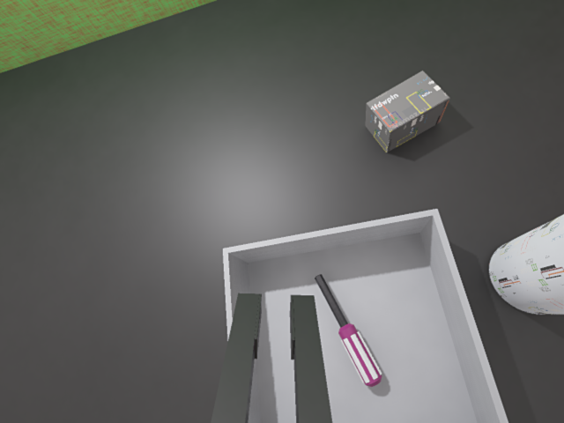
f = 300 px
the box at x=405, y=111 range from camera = 31 centimeters.
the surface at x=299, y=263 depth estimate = 32.4 centimeters.
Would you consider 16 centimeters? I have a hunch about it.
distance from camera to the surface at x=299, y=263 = 32.4 centimeters.
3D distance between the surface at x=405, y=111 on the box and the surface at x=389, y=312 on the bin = 20.1 centimeters.
